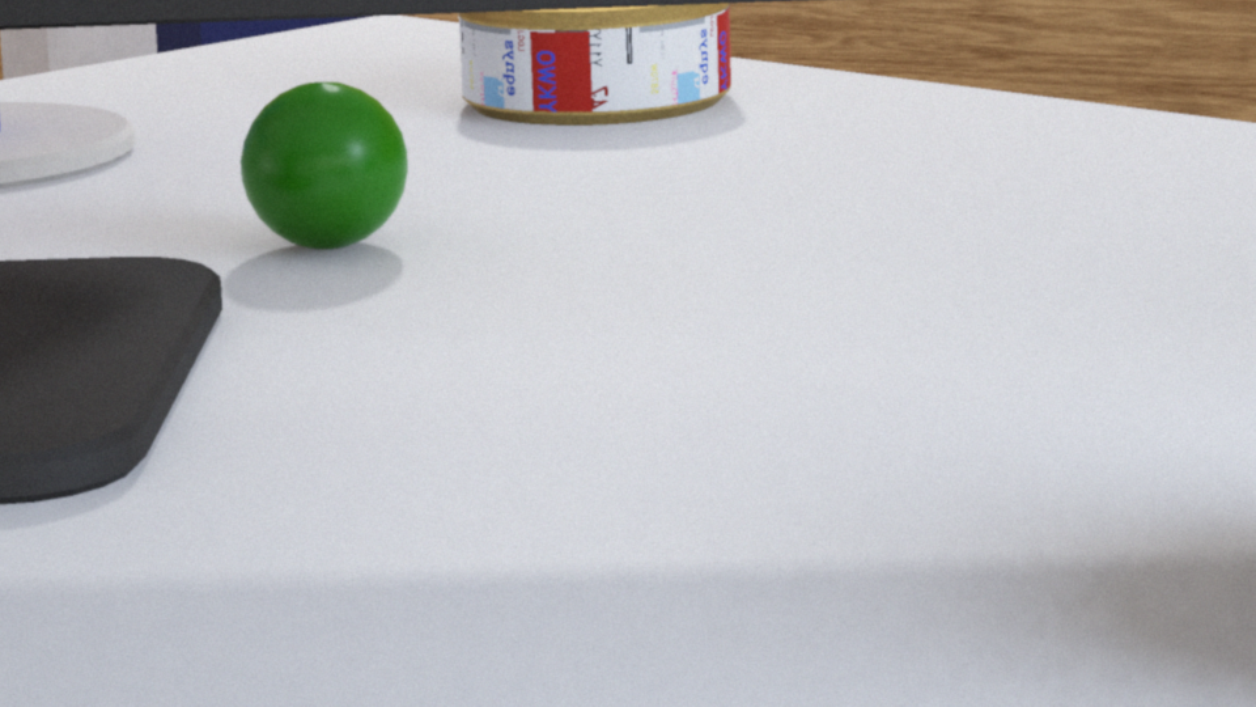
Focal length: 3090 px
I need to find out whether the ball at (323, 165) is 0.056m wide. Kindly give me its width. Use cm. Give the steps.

Depth ≈ 77.6 cm
Endpoints: (241, 165), (407, 165)
Size in pixels = 407 - 241 = 166 px
Physical size = depth * size in pixels / focal length = 77.6 * 166 / 3090 = 4.2 cm
